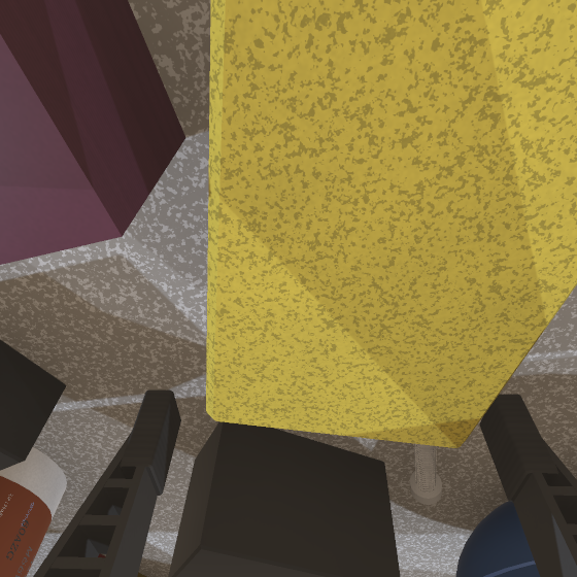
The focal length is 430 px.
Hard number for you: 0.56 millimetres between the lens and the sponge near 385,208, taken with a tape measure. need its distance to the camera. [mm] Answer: I think there's been a mix-up: it looks like 63 millimetres, not 0.56 millimetres.
